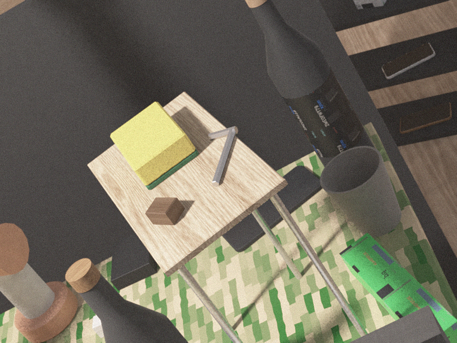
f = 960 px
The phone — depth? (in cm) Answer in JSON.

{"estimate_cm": 136.2}

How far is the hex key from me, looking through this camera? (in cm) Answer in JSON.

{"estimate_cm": 95.8}

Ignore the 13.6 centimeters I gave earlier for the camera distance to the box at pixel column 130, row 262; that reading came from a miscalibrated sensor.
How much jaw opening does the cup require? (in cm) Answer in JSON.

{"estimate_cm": 7.3}

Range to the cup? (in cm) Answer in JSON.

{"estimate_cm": 117.7}

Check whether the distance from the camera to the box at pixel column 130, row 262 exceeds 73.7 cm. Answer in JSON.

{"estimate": true}

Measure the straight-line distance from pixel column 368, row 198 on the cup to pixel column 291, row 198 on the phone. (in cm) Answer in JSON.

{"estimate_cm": 20.3}

